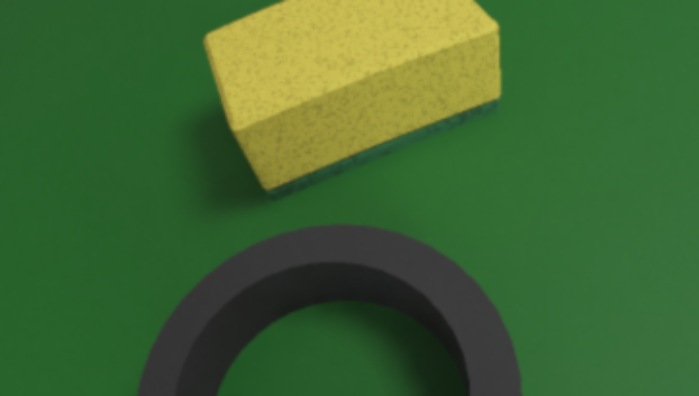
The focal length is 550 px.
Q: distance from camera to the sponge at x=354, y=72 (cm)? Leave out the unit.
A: 16.8
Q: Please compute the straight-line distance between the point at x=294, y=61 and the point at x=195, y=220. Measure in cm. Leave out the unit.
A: 7
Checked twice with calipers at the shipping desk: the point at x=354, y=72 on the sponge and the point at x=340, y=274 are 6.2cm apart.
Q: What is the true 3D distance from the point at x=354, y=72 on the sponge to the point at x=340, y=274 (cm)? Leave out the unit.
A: 6.2
